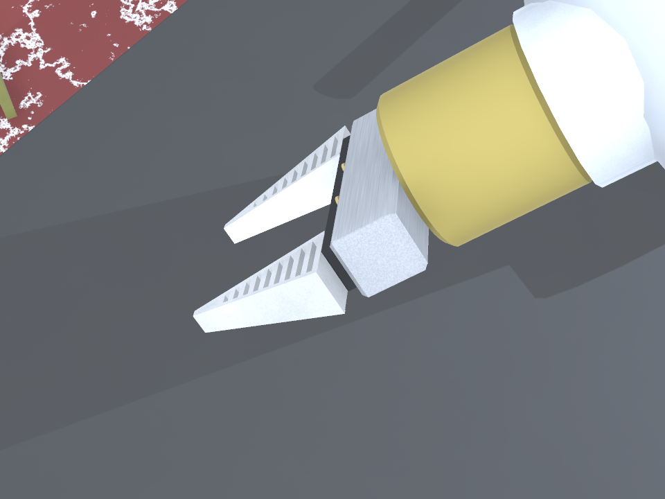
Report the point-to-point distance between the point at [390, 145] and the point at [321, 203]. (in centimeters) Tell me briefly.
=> Straight-line distance, the point at [390, 145] to the point at [321, 203]: 9.5 centimeters.
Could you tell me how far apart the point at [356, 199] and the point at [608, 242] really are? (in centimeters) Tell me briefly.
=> From the point at [356, 199] to the point at [608, 242] it is 45.5 centimeters.
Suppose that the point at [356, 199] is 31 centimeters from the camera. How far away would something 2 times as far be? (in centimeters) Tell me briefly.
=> That comes to 62 centimeters.
